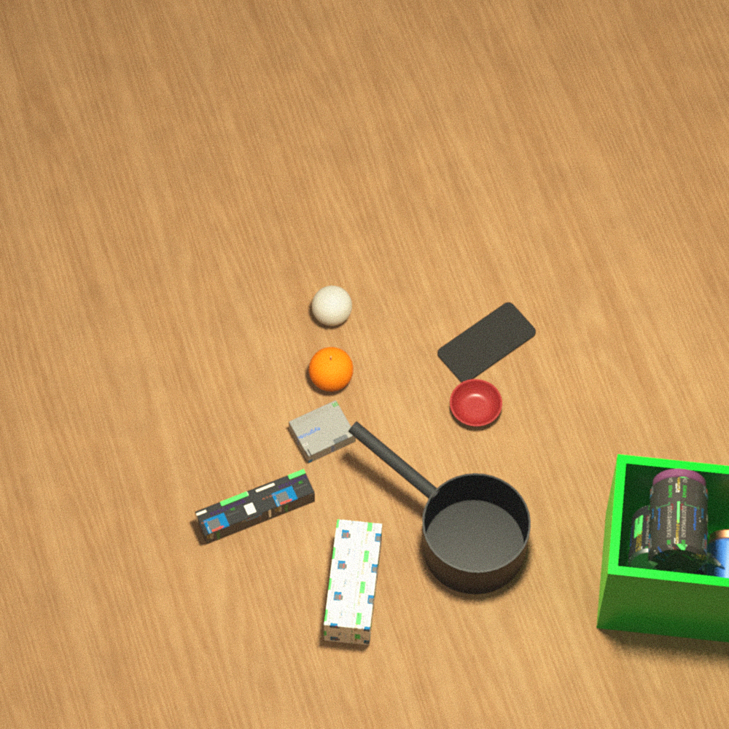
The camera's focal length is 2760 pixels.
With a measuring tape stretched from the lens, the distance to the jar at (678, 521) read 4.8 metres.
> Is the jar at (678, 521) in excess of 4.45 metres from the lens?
yes
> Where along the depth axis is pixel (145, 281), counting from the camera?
The camera is 5.34 metres from pixel (145, 281).
